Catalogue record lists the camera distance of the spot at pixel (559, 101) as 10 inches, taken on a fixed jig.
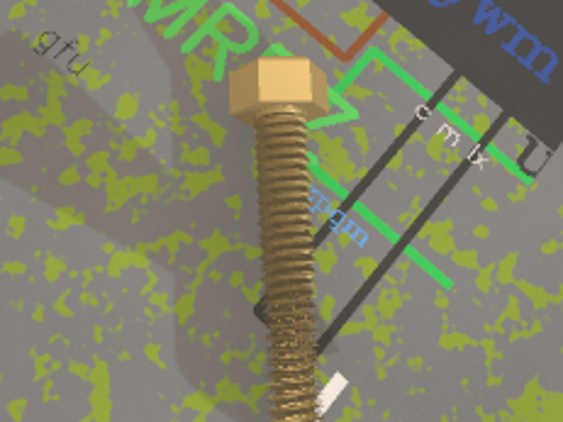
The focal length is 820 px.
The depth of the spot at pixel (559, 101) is 10 inches.
